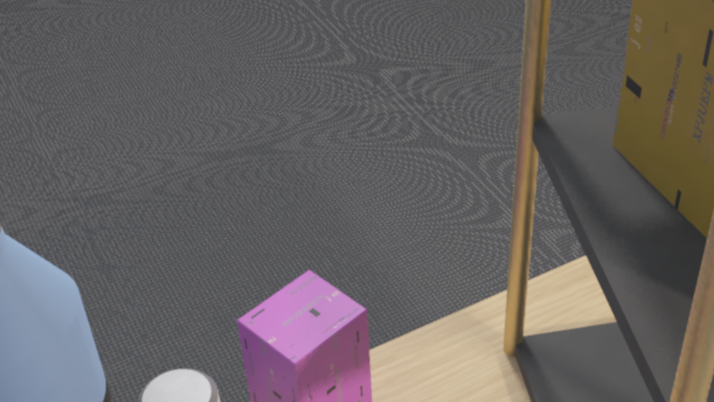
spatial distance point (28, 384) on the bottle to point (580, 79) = 2340mm
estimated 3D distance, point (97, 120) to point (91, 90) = 145mm
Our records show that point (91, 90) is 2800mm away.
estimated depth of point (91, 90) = 2800mm
